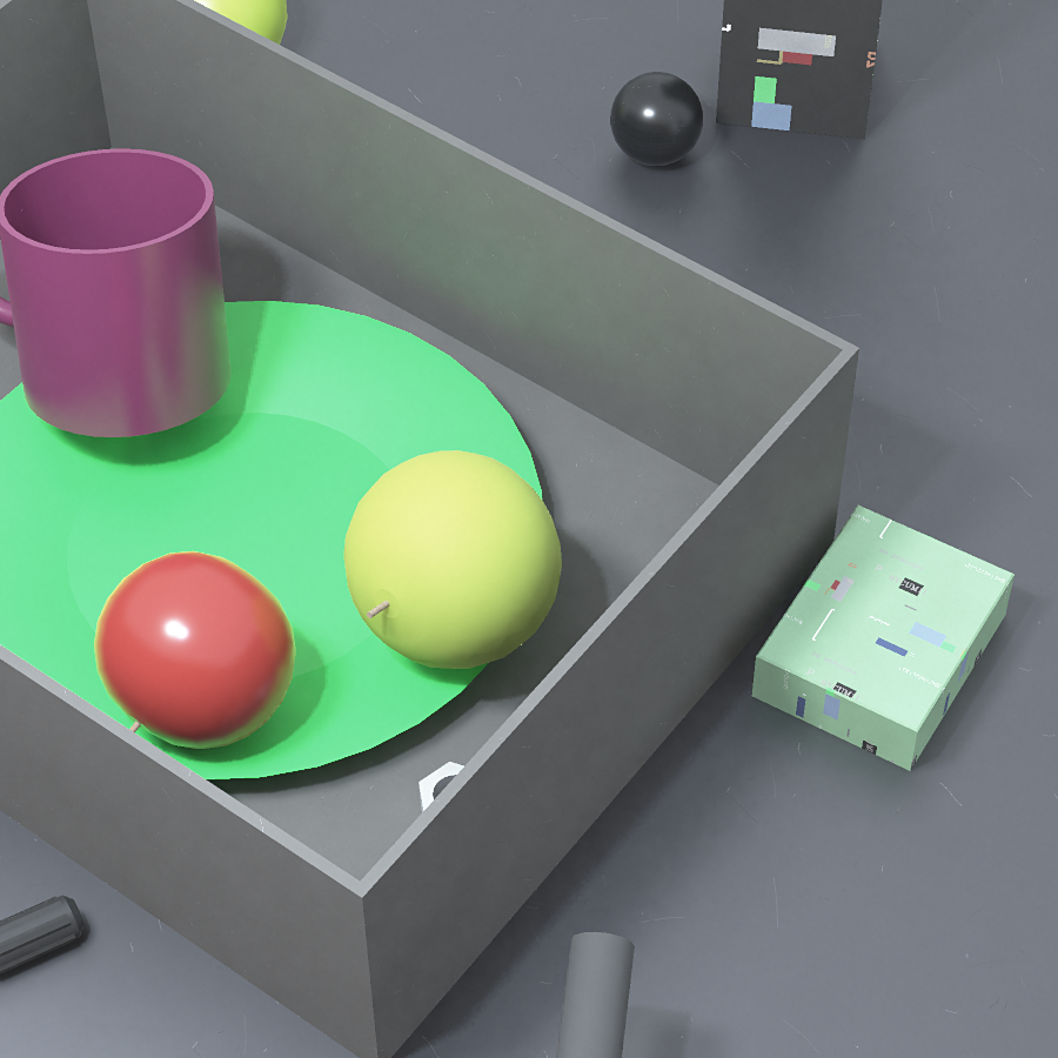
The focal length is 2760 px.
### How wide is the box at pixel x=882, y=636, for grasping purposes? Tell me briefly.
Around 2.9 in, I'd say.

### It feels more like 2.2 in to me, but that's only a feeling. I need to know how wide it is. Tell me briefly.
Probably around 2.9 in.

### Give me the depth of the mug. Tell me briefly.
Roughly 42.6 in from the viewpoint.

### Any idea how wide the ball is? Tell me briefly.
About 1.6 in.

